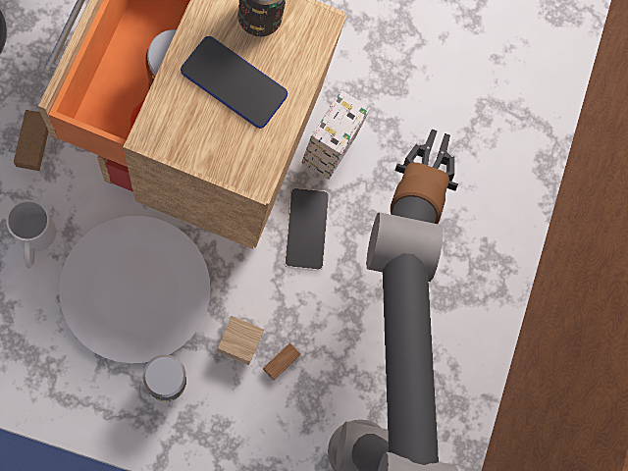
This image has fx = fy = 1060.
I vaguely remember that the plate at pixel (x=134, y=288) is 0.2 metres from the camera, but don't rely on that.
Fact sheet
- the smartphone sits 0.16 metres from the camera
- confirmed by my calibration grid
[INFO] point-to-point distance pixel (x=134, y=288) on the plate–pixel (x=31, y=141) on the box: 0.3 metres.
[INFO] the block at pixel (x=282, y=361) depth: 1.8 metres.
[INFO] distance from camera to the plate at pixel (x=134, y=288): 1.8 metres.
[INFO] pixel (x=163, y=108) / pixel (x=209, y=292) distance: 0.4 metres.
